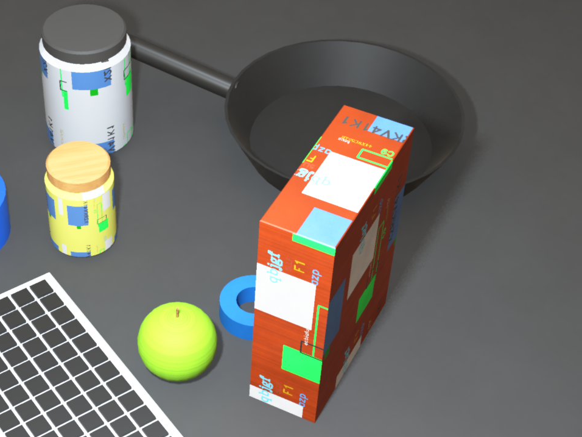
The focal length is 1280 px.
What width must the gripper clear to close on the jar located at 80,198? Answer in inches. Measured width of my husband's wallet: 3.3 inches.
~2.4 inches

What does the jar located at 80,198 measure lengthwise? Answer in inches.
~4.2 inches

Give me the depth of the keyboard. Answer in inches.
~41.6 inches

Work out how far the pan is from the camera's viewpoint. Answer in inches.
~54 inches

